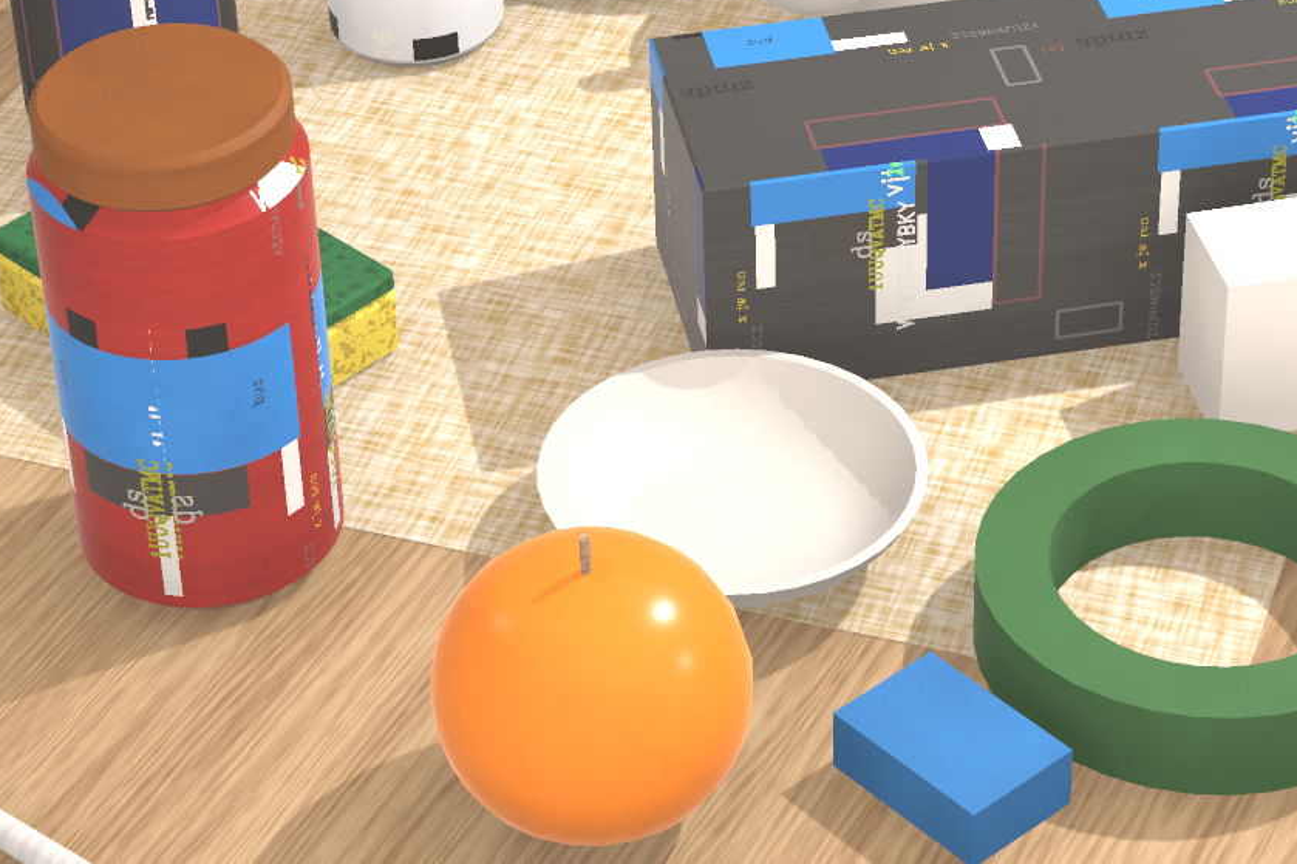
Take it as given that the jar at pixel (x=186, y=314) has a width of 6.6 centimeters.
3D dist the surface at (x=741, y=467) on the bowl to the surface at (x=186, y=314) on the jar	16.8 centimeters
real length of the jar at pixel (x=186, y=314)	14.6 centimeters
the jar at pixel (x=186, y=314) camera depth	93 centimeters
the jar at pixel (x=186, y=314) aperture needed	6.6 centimeters
